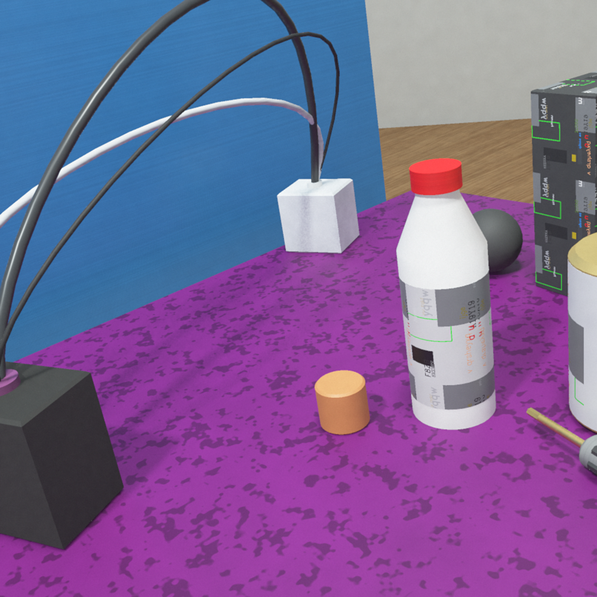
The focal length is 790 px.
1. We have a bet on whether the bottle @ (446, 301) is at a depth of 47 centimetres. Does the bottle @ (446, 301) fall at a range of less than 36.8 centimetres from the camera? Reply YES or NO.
NO.
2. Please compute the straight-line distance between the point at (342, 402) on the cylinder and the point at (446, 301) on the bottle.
9.5 centimetres.
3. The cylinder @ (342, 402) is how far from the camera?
50.2 centimetres.
